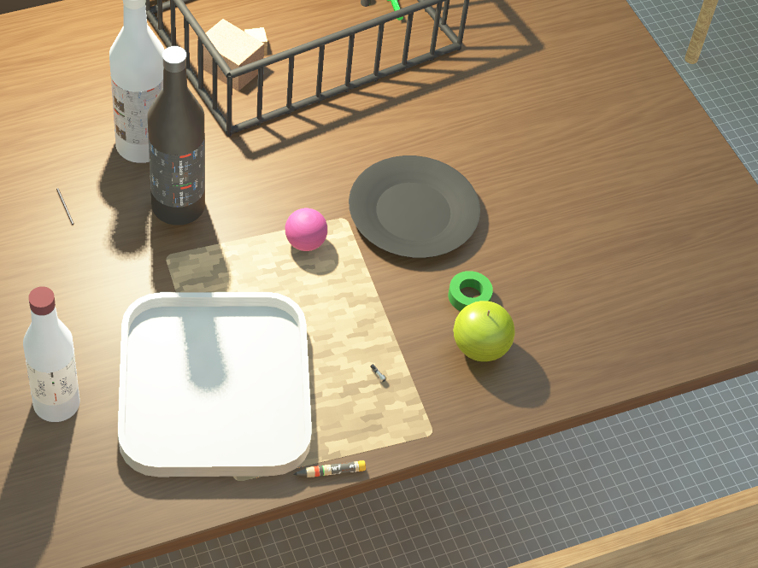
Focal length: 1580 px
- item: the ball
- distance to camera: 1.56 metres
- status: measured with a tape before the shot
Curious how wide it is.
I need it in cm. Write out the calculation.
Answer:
Distance = 156.0 cm (your figure)
Edge pixels: (284, 229), (327, 229)
Apparent size = 327 − 284 = 43 px
True size = distance × apparent size / focal length = 156.0 × 43 / 1580 = 4.2 cm
